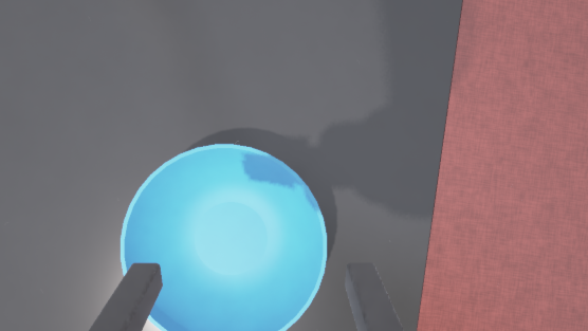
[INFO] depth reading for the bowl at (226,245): 0.31 m
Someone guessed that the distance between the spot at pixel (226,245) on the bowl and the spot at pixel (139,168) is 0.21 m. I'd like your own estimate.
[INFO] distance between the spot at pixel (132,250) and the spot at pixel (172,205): 0.05 m
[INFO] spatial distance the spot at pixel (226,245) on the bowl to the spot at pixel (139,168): 0.11 m
